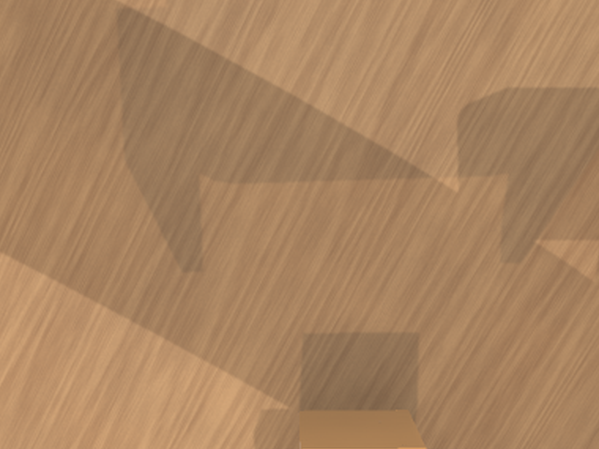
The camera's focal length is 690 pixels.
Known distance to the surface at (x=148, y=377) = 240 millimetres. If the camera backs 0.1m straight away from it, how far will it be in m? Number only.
0.34

